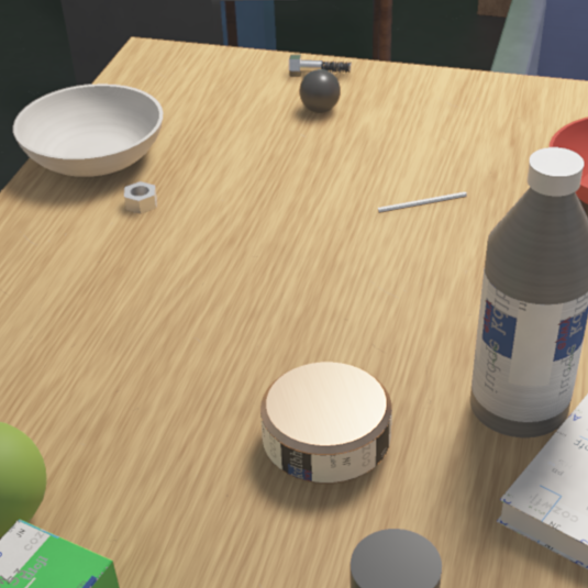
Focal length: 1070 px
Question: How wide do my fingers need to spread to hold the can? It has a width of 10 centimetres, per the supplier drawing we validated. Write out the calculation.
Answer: Physical size: about 10.0 cm (from the question)
So the width is 10.0 cm.
